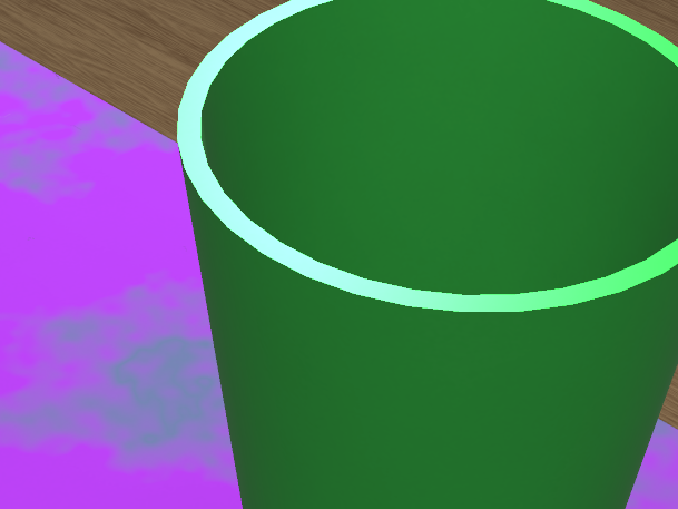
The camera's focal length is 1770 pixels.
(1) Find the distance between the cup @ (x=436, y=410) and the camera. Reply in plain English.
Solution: Looks like 21.7cm.
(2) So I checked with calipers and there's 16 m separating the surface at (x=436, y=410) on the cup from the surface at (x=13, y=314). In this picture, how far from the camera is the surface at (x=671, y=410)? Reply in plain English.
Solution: Around 144.8cm.
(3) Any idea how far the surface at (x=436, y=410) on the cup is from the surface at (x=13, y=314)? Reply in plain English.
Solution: 16 m can't be right. It looks like about 16.2cm.
